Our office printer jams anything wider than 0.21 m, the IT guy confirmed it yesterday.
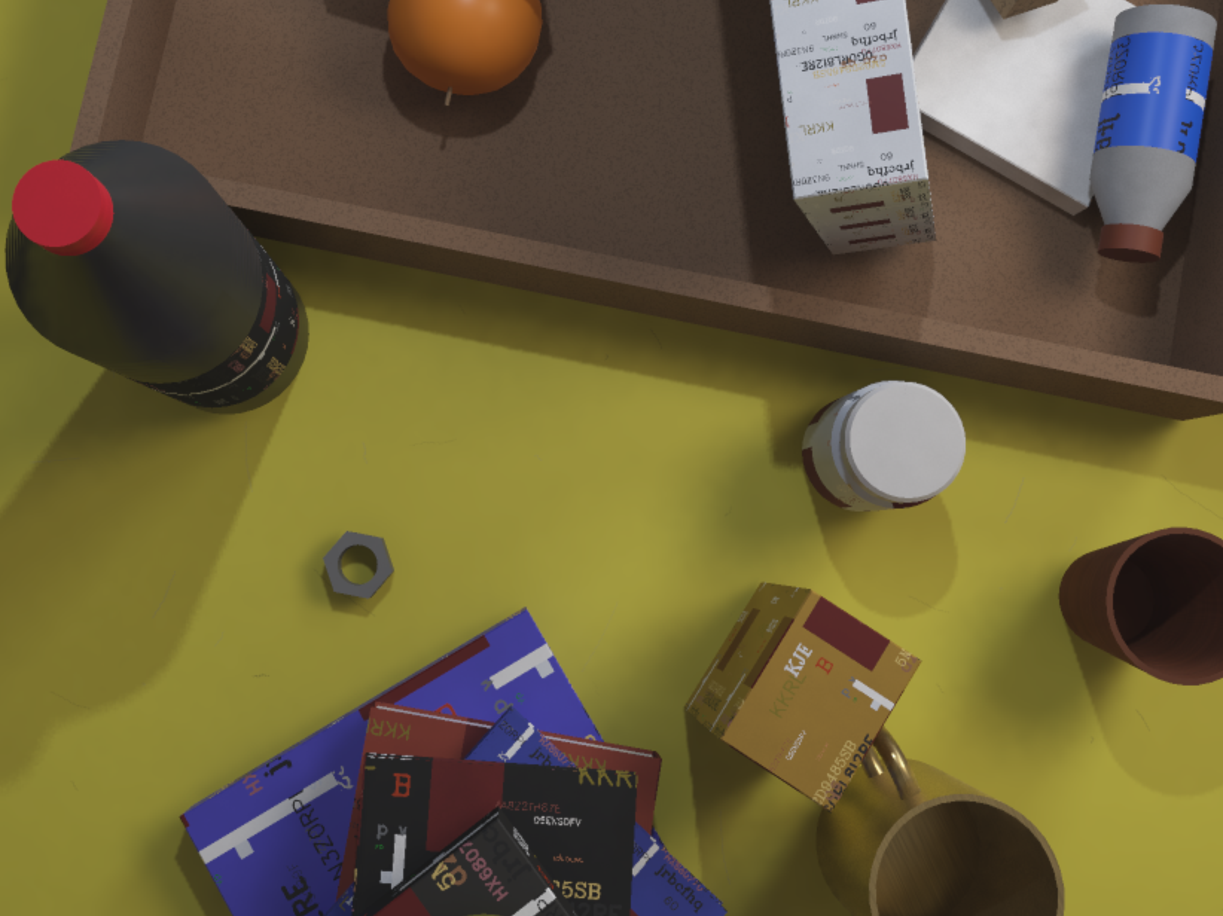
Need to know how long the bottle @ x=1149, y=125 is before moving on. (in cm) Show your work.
Depth: about 74.5 cm
Opposite edges: (1128, 260), (1168, 5)
Size in the image = sqrt((1168 - 1128)^2 + (260 - 5)^2) = 258 px
Focal length: about 1460 px
True size = depth * size in the image / focal length = 74.5 * 258 / 1460 = 13.2 cm
